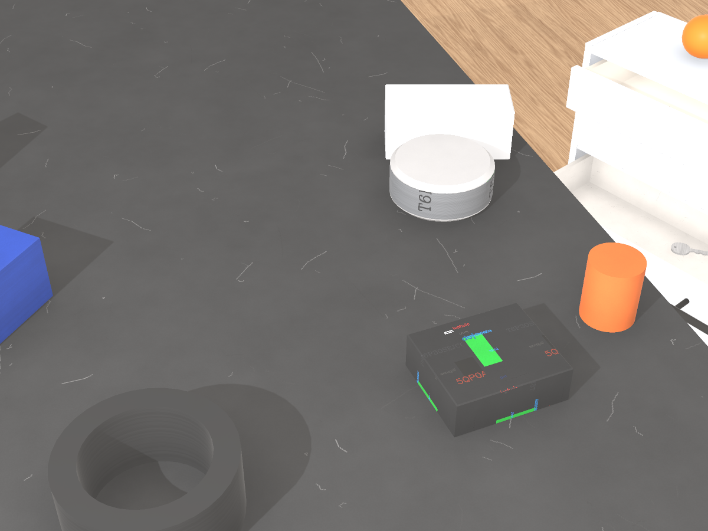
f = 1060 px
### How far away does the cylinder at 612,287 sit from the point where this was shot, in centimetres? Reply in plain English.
About 72.1 cm from the camera.

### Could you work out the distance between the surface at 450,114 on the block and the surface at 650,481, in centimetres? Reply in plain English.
Close to 37.3 cm.

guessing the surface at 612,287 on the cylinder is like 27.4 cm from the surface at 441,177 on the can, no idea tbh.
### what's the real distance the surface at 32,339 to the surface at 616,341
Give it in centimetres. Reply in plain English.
Looks like 40.7 cm.

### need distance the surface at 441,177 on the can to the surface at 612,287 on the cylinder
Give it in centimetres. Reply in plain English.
roughly 17.8 cm

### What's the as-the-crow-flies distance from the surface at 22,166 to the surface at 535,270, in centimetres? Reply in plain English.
About 44.6 cm apart.

